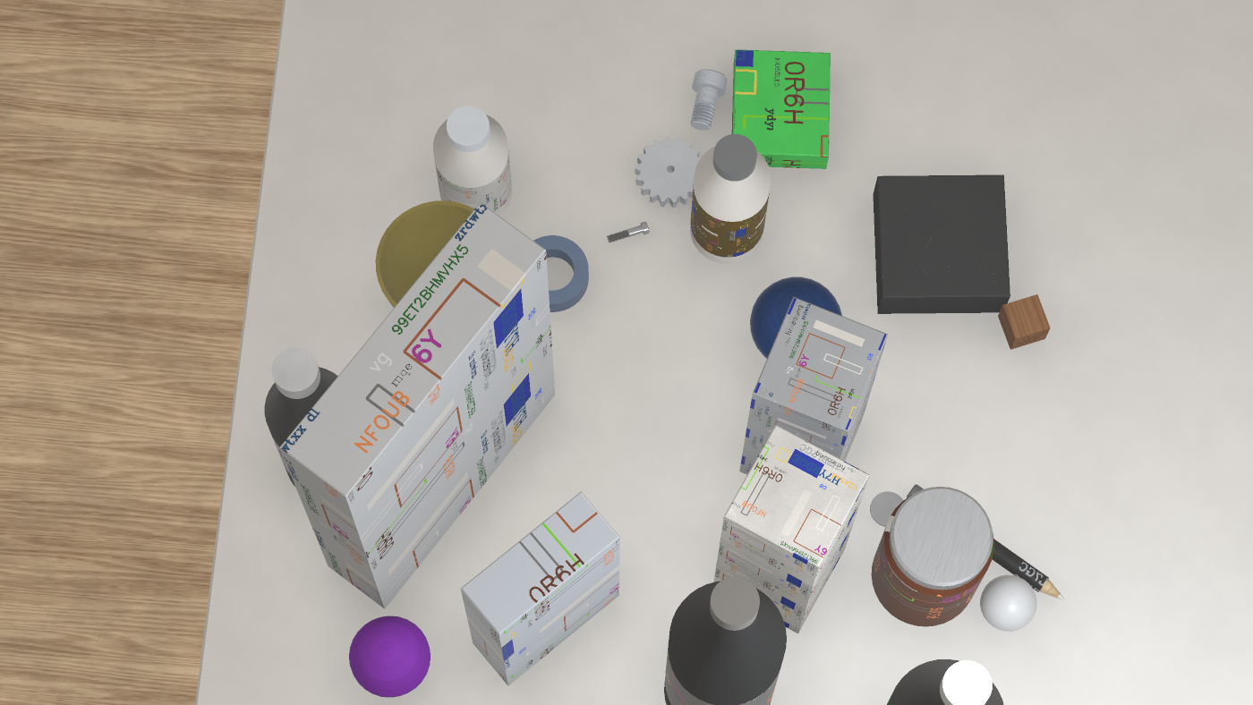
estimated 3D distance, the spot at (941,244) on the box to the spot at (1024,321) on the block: 0.3ft
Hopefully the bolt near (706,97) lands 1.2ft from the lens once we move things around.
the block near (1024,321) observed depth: 7.1ft
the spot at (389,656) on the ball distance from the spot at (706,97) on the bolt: 1.6ft
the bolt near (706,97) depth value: 7.3ft
